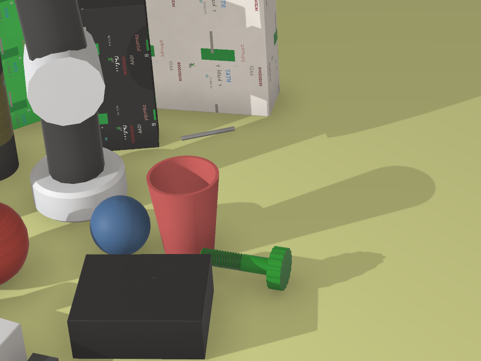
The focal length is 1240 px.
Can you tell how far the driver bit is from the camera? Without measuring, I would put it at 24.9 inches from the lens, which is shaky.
That's 52.7 inches.
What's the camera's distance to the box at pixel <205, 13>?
The box at pixel <205, 13> sits about 52.1 inches away.
